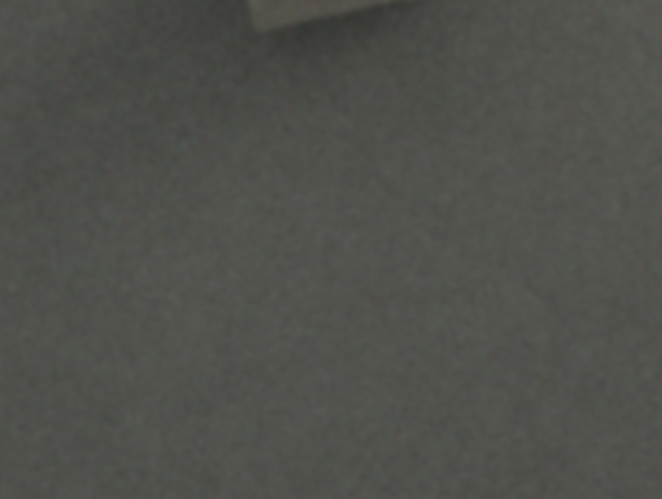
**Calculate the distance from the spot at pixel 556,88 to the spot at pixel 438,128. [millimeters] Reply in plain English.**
About 40 mm apart.

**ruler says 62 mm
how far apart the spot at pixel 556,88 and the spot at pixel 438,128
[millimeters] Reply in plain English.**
The answer is 62 mm.

